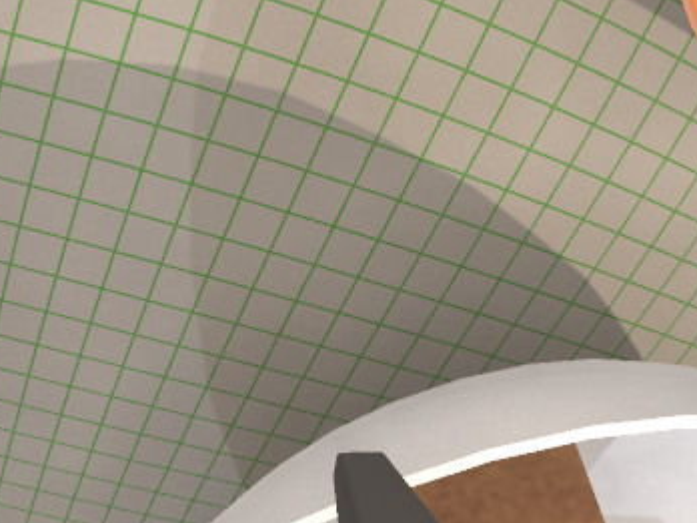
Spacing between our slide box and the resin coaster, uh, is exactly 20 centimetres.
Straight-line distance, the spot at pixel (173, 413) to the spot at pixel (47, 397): 3 centimetres.
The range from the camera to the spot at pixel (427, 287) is 18 centimetres.
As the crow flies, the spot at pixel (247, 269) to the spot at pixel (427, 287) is 4 centimetres.
